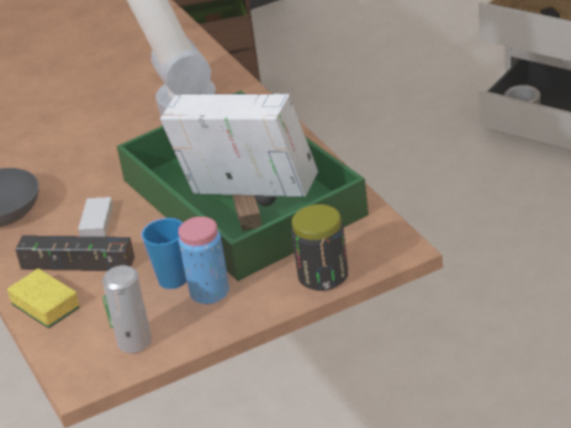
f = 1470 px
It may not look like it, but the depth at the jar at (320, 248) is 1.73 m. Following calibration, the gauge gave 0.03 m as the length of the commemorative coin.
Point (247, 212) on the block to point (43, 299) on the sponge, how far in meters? 0.28 m
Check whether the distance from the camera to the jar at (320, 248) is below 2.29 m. yes
